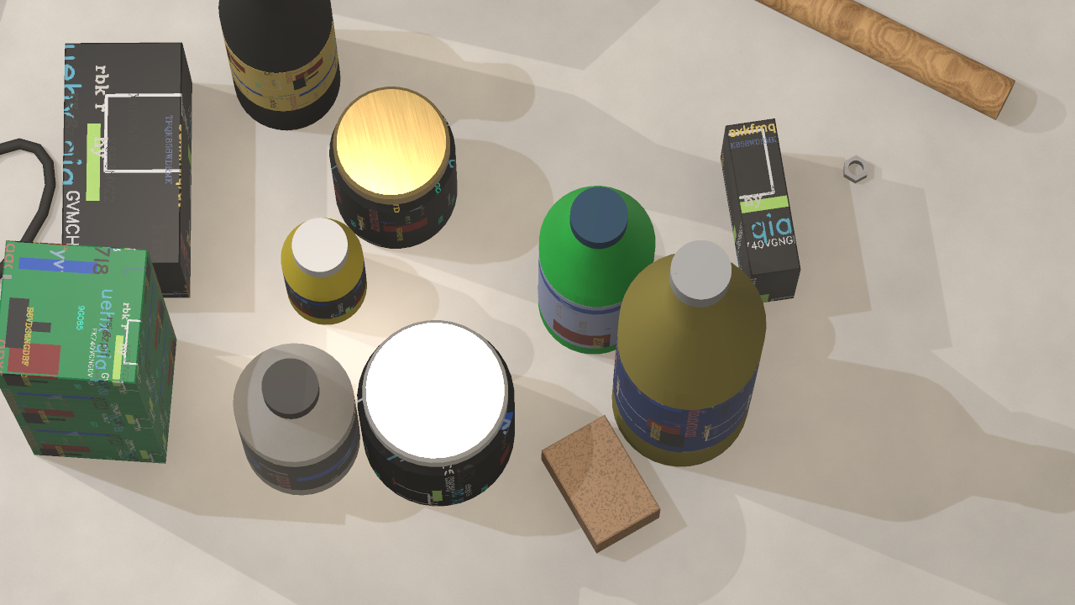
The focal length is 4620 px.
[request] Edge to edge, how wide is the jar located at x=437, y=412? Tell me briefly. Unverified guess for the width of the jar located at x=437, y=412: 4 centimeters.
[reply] The span of the jar located at x=437, y=412 from edge to edge is 8 centimeters.
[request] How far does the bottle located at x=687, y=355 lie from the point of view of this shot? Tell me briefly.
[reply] The bottle located at x=687, y=355 is at a depth of 234 centimeters.
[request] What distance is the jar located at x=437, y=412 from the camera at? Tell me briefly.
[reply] The camera is separated from the jar located at x=437, y=412 by 244 centimeters.
